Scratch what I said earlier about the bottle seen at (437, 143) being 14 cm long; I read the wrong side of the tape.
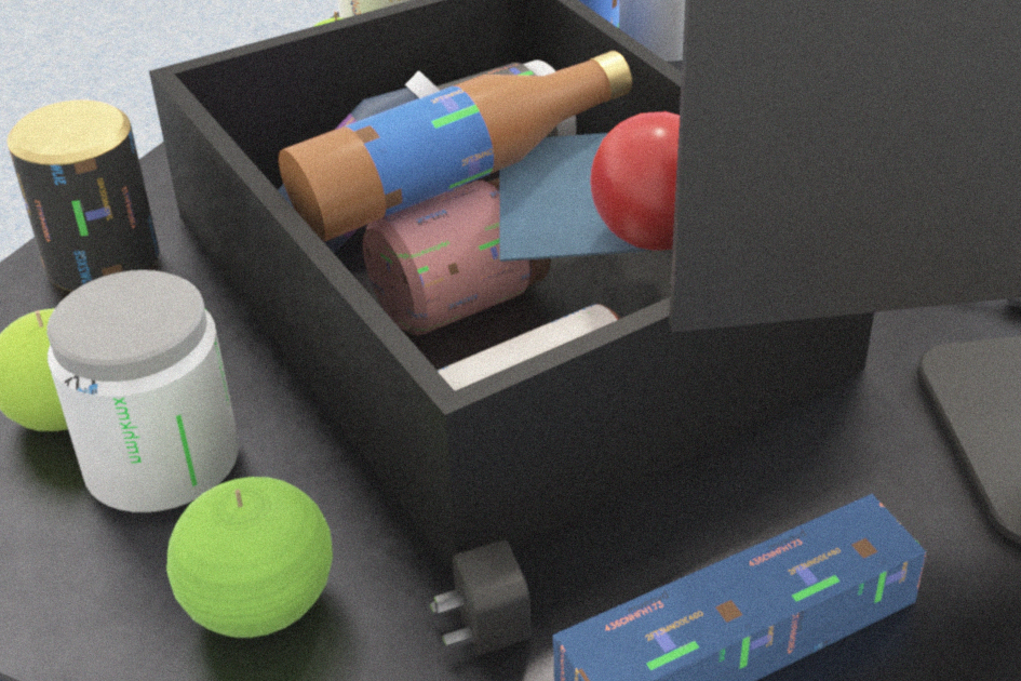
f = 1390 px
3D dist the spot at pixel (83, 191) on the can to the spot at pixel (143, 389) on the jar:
21.5 cm
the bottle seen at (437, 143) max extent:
23.5 cm
